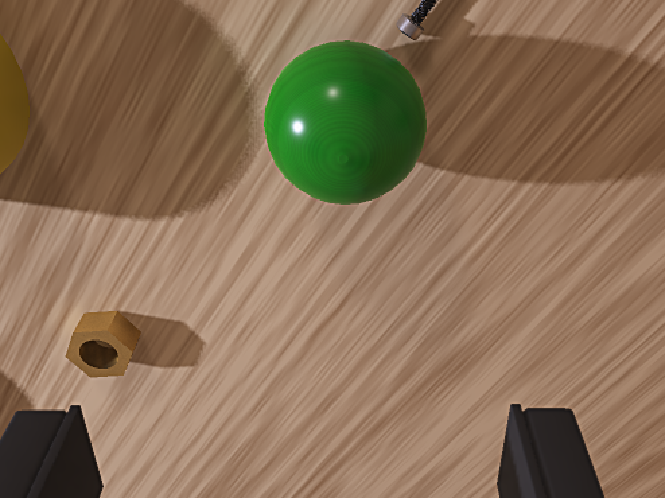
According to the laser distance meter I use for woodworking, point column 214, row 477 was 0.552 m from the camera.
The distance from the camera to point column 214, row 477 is 0.552 m.
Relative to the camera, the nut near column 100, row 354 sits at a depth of 0.474 m.
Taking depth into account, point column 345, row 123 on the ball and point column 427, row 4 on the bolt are 0.087 m apart.
